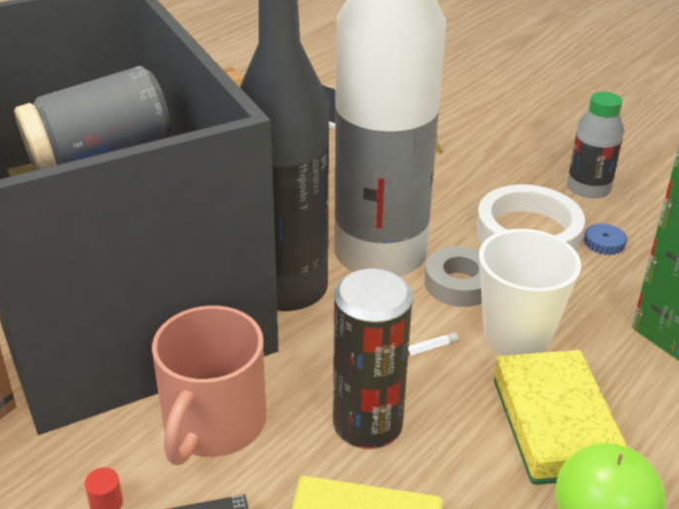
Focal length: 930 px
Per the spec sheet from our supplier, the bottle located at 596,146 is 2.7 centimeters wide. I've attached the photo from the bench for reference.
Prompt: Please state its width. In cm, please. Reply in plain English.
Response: 2.7 centimeters

